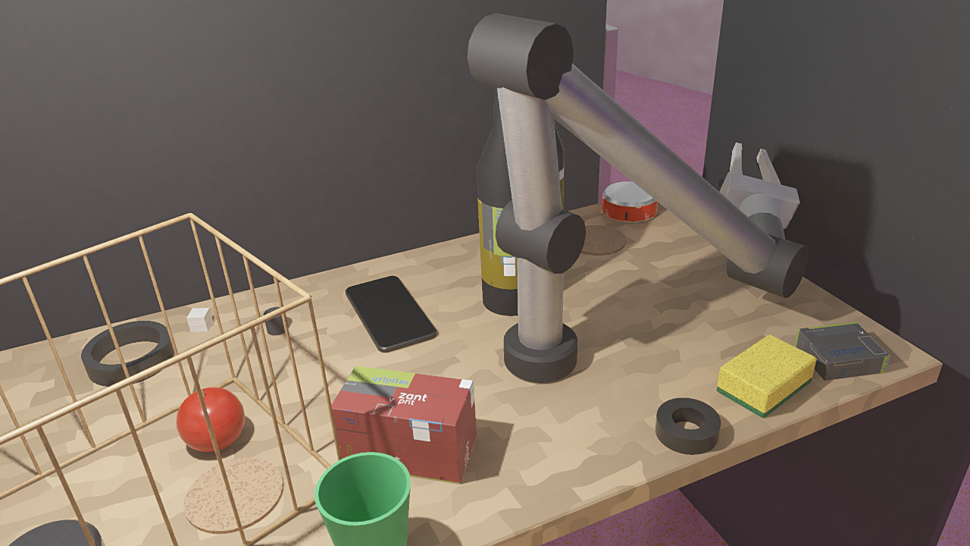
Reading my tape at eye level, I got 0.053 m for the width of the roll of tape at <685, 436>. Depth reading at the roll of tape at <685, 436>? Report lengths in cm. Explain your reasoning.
Physical size = 5.3 cm (as stated)
Opposite edges: (656, 420), (719, 431)
Size in the image = sqrt((719 - 656)^2 + (431 - 420)^2) = 64 px
Focal length: about 750 px
Depth = focal length * physical size / size in the image = 750 * 5.3 / 64 = 62.1 cm
